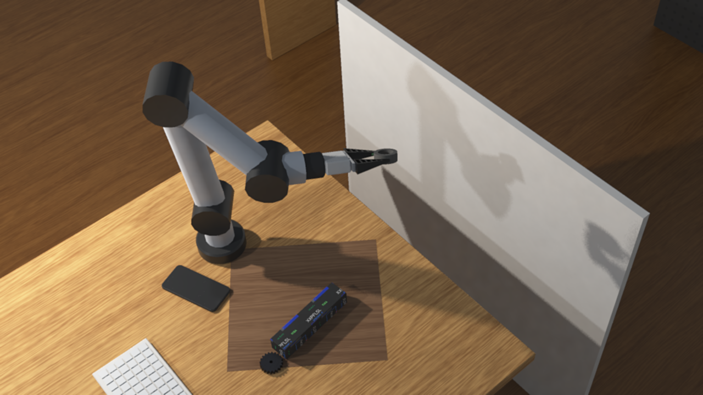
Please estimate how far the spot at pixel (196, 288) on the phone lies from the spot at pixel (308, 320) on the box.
~0.28 m

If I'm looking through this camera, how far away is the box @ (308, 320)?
~1.86 m

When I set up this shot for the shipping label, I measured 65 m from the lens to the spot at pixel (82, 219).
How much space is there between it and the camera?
It looks closer to 3.04 m, so I'd double-check that 65 m.

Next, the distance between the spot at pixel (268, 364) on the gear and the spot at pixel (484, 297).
~0.83 m

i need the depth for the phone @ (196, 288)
~1.96 m

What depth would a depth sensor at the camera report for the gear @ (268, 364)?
~1.83 m

